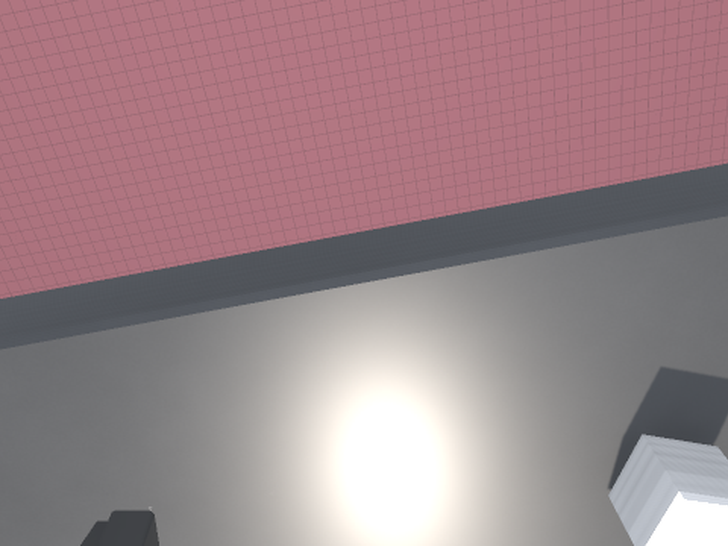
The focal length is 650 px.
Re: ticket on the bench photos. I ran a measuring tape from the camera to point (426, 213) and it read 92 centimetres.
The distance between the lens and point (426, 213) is 92 centimetres.
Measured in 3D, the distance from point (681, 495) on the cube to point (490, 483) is 4.2 centimetres.
